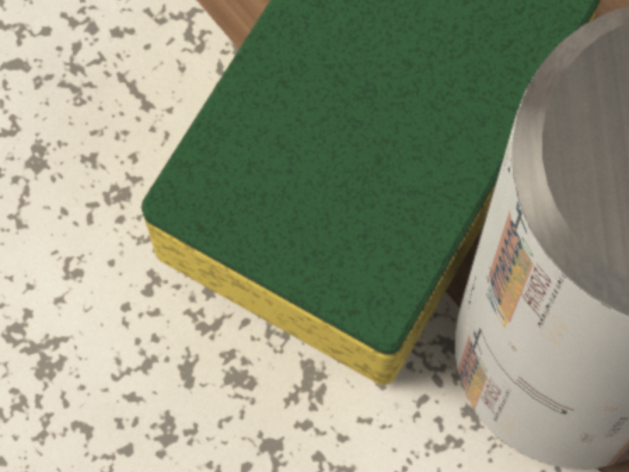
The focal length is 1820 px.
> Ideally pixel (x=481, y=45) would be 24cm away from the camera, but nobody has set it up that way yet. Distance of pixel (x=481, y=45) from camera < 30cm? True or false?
False
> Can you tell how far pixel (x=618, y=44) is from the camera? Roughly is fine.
28cm
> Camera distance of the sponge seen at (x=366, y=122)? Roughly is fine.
38cm
